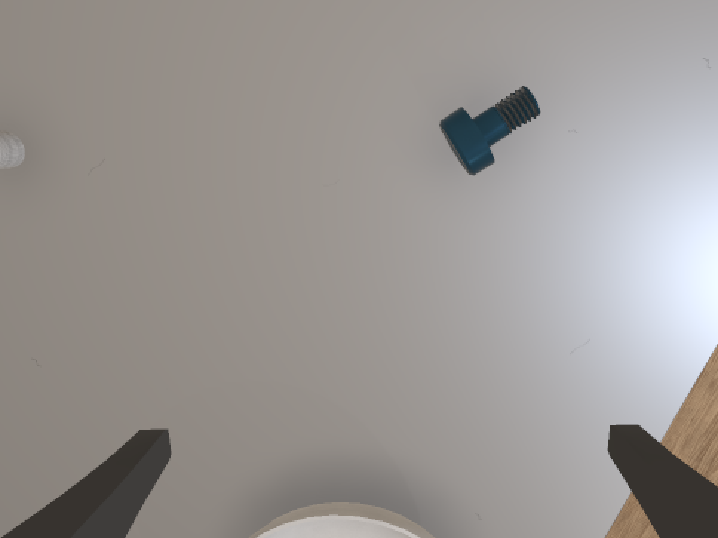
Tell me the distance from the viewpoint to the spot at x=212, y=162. 34.3 centimetres
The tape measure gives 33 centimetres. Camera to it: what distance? 33 centimetres
